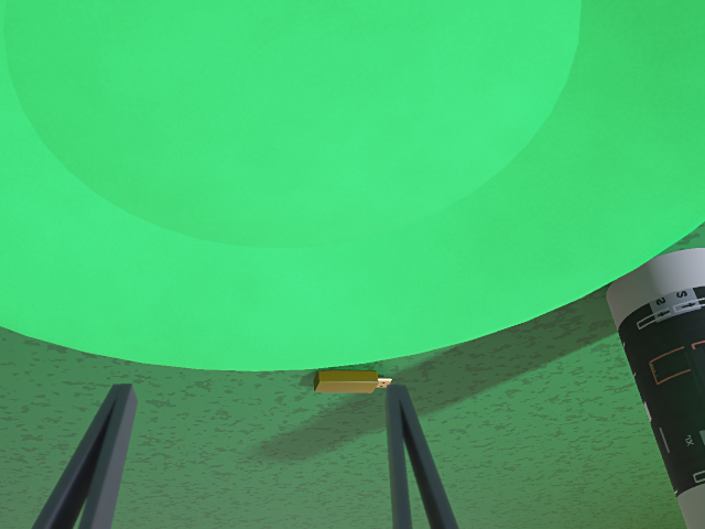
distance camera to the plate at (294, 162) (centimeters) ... 17.6
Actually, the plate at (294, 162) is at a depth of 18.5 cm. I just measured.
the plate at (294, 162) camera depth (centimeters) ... 18.5
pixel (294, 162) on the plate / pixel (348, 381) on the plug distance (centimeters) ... 15.3
